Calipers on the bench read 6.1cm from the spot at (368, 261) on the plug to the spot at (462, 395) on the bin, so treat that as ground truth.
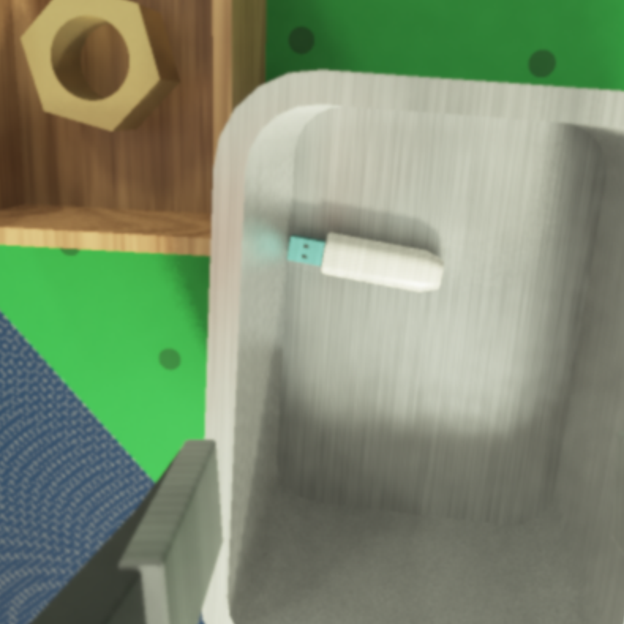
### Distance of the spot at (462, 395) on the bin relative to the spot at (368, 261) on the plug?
6.1cm

